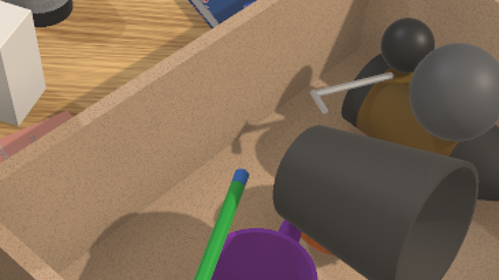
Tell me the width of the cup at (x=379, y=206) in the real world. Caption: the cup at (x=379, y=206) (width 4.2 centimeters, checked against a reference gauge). 4.2 centimeters
